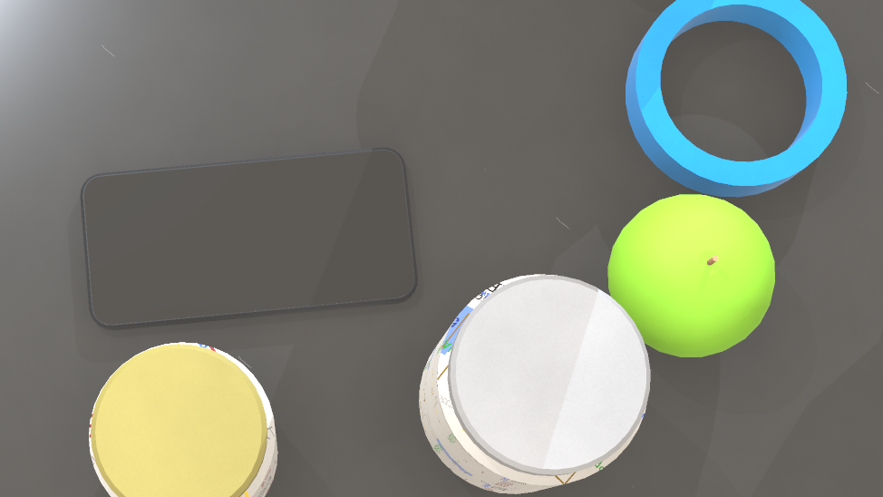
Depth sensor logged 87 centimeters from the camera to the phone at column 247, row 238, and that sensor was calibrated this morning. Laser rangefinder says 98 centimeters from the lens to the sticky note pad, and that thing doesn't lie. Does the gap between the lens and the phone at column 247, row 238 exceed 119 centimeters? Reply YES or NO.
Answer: NO
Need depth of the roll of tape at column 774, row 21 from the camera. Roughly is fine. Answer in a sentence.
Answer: The depth of the roll of tape at column 774, row 21 is 88 centimeters.
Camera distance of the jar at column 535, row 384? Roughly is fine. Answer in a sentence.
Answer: Seen from the camera, the jar at column 535, row 384 lies at a depth of 73 centimeters.
